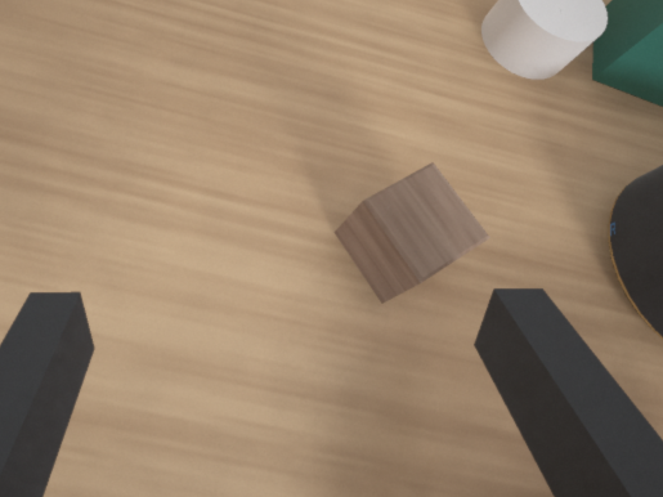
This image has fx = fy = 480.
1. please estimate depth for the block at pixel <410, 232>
about 15.3 centimeters
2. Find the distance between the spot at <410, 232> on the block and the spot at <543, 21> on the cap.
about 12.5 centimeters
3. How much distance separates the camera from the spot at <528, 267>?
about 20.1 centimeters
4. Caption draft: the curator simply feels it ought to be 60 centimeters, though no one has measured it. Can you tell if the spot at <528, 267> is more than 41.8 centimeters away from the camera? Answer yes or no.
no
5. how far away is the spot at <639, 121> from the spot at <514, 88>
about 6.3 centimeters
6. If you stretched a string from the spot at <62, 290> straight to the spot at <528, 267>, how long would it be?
about 16.9 centimeters
